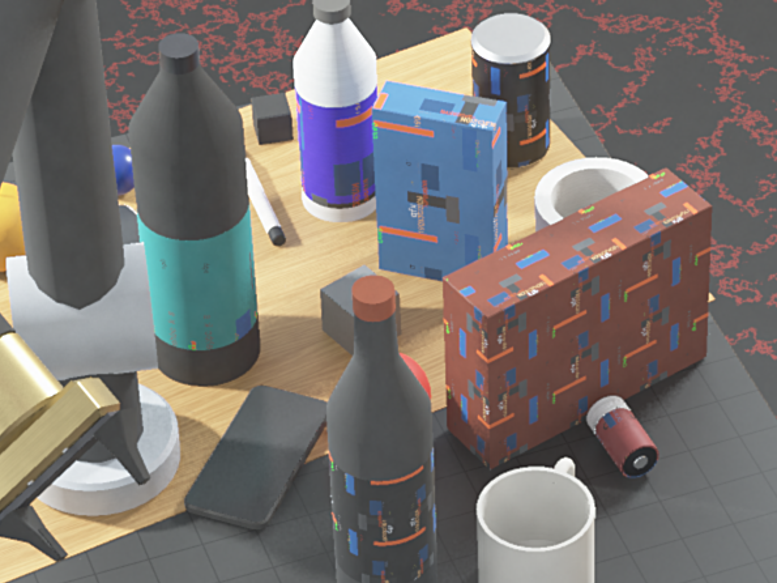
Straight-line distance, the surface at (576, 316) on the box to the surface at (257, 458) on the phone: 0.27 m.
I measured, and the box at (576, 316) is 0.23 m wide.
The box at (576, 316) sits 2.71 m from the camera.
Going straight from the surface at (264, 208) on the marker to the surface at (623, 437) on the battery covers 0.41 m.
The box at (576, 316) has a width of 0.23 m.
